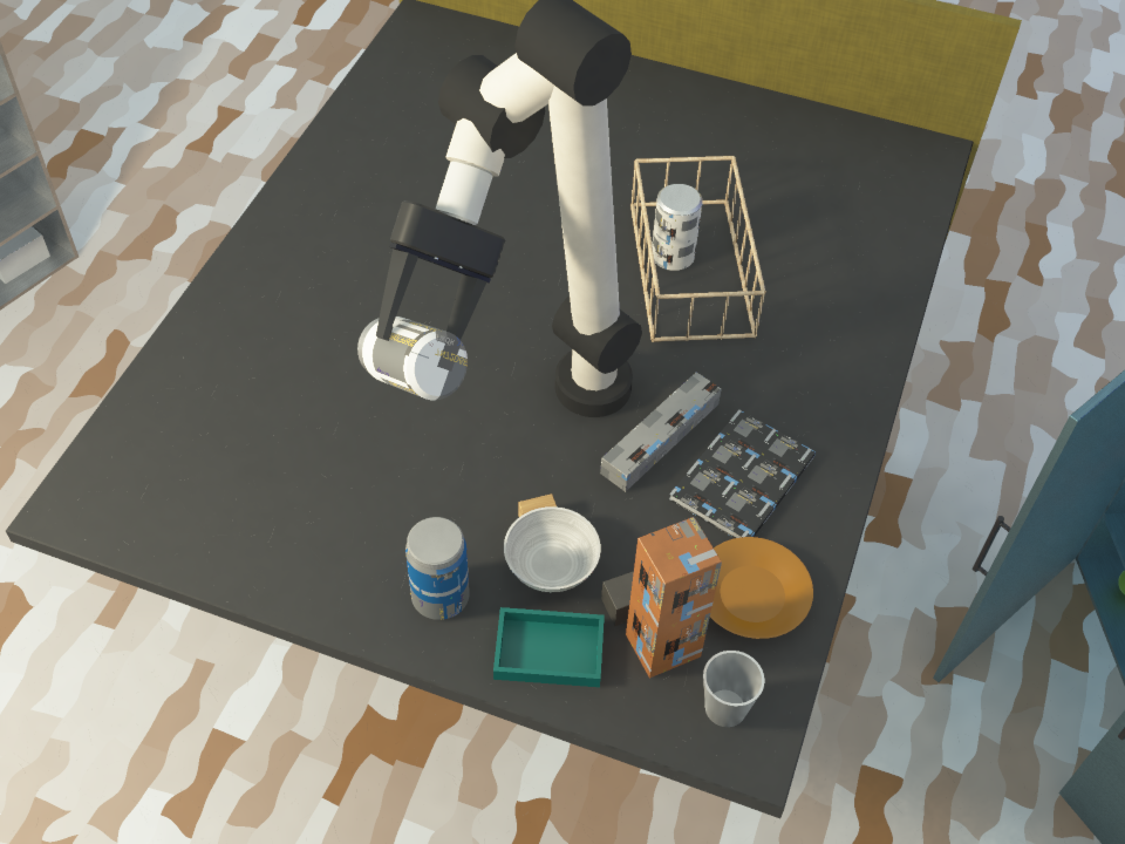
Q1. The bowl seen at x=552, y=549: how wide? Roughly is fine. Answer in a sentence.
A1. The true width of the bowl seen at x=552, y=549 is 11 cm.

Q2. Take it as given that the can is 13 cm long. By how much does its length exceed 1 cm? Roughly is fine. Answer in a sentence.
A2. That would be 12 cm.

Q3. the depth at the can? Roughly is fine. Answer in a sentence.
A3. In camera coordinates, the can has a depth of 196 cm.

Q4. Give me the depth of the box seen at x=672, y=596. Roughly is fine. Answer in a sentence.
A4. The range from the camera to the box seen at x=672, y=596 is 148 cm.

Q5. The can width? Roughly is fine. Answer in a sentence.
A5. In reality, the can is 6 cm wide.

